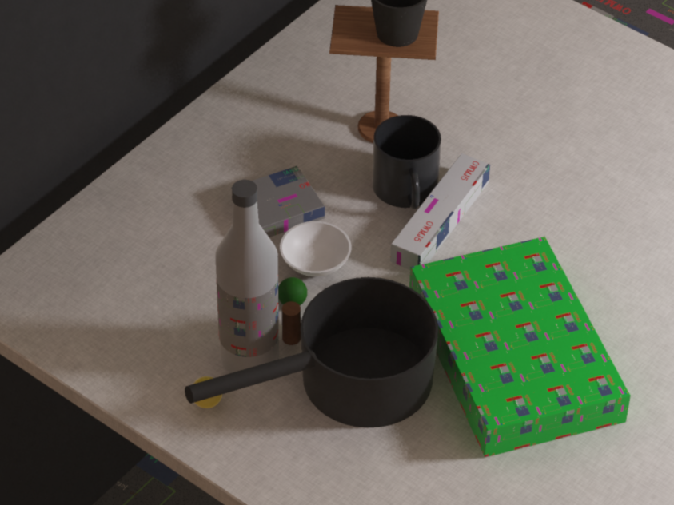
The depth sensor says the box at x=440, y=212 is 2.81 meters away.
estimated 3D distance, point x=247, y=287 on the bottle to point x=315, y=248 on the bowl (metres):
0.29
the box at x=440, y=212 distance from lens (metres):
2.81
